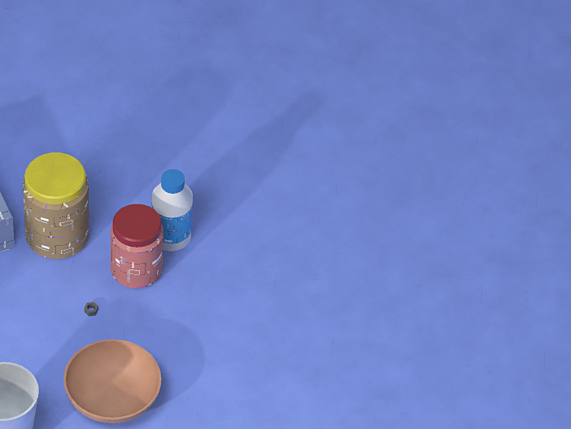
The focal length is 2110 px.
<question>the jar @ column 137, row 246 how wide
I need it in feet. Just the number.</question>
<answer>0.2</answer>
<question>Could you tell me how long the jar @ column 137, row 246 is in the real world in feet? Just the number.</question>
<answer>0.4</answer>
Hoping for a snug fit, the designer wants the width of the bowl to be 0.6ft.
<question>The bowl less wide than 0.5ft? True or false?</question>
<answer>true</answer>
